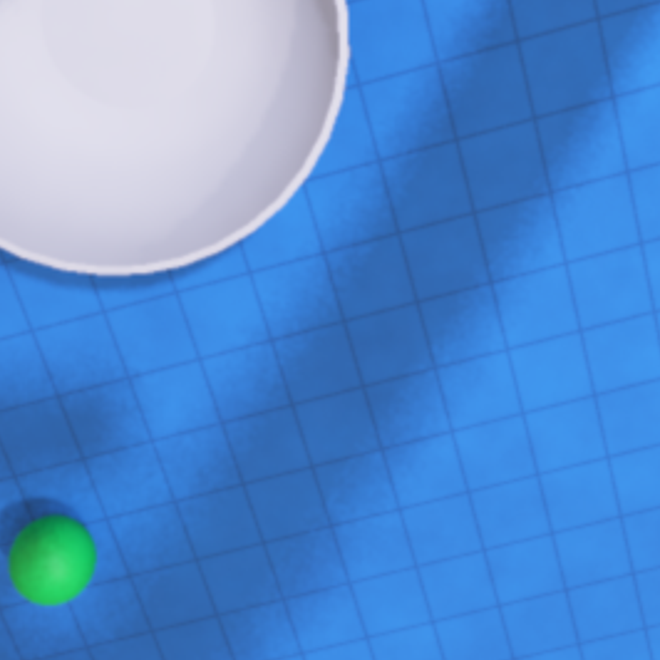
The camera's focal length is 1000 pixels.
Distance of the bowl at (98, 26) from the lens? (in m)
0.395
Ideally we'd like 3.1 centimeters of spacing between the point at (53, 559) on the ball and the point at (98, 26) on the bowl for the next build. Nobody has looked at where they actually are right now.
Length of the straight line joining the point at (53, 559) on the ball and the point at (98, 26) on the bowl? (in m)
0.238
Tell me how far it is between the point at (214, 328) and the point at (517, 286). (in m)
0.139
